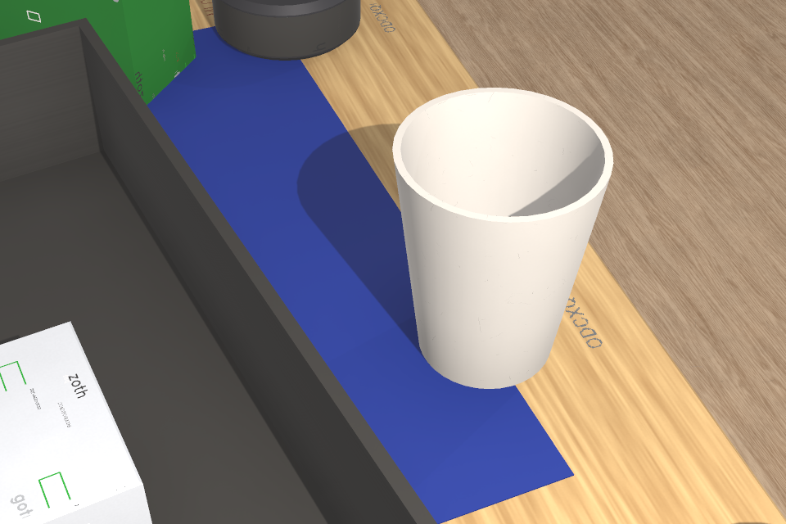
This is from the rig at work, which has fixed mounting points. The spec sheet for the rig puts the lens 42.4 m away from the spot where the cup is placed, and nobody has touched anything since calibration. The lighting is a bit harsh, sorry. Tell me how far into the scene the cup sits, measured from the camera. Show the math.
42.4 m can't be right, so I'll go by the picture.
Real size: about 7.1 cm
Opposite edges: (406, 249), (594, 223)
Size in pixels = sqrt((594 - 406)^2 + (249 - 223)^2) = 190 px
Focal length: about 1140 px
Distance from the camera = focal length * real size / size in pixels = 1140 * 7.1 / 190 = 42.6 cm
